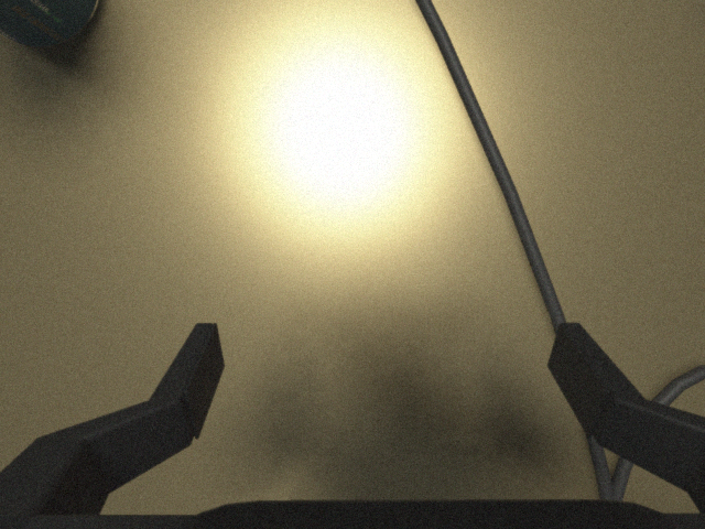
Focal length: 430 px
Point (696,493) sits 3.3 inches from the camera.
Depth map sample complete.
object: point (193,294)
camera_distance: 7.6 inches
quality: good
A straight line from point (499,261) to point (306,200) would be 3.5 inches long.
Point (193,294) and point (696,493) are 7 inches apart.
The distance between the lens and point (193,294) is 7.6 inches.
